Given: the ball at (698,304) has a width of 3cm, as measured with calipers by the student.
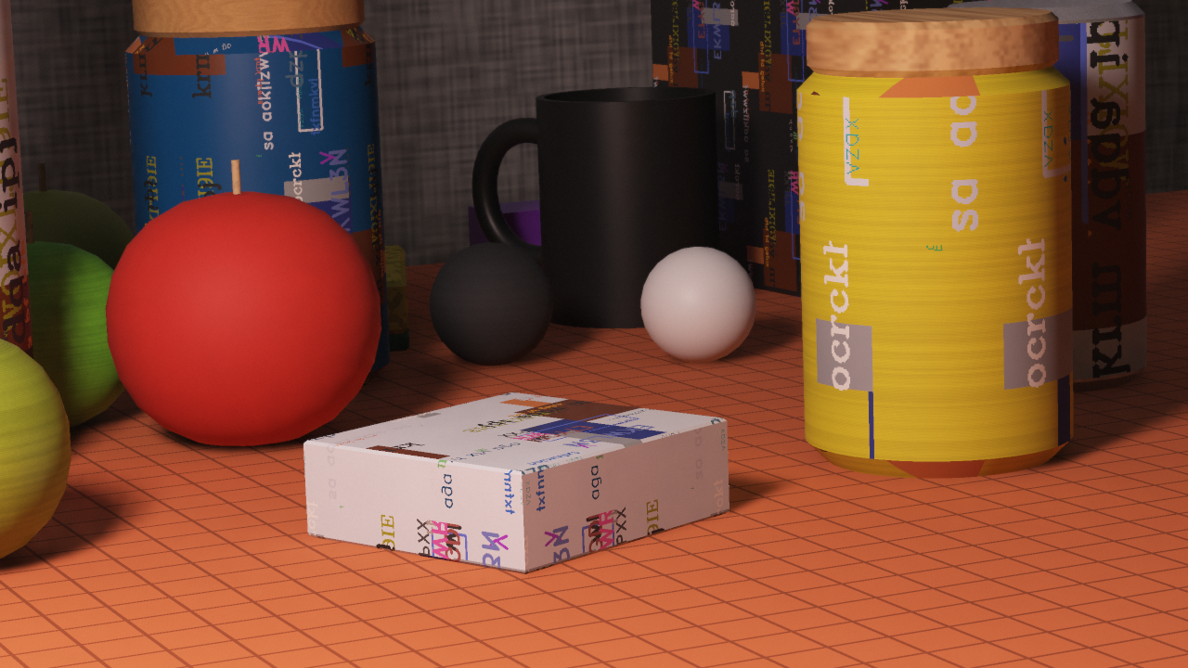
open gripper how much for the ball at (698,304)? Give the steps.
Real size ≈ 3.0 cm, as given
There's nothing to calculate: the width is 3.0 cm.
